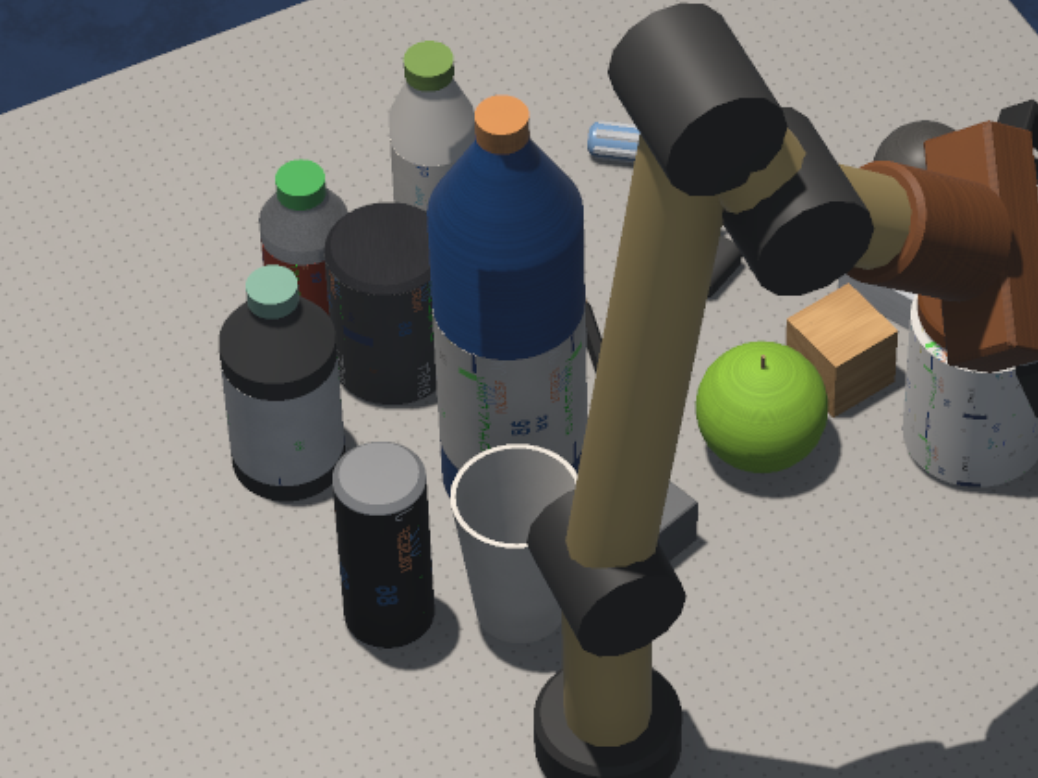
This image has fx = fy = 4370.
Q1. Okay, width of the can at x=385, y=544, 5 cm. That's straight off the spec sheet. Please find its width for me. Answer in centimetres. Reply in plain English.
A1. Measured across, the can at x=385, y=544 comes to 5 cm.

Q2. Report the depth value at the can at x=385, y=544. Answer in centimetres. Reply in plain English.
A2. The can at x=385, y=544 sits 240 cm from the camera.

